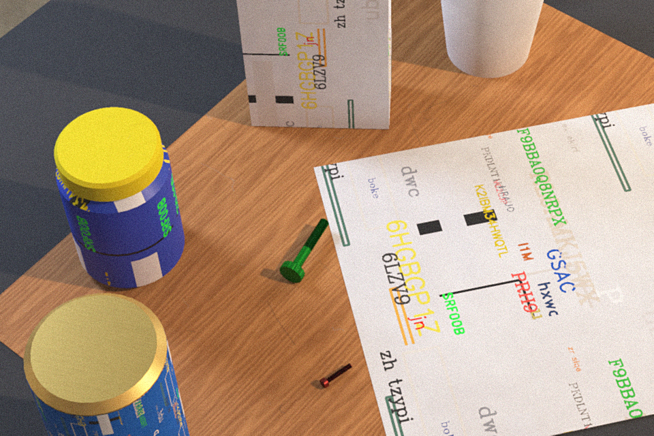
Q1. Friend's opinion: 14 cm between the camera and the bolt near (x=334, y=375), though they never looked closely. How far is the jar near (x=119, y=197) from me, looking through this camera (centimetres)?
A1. About 74.5 cm

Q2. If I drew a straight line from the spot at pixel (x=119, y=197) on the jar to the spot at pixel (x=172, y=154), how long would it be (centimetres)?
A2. About 13.2 cm

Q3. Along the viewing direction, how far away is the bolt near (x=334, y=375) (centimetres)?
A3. About 76.7 cm

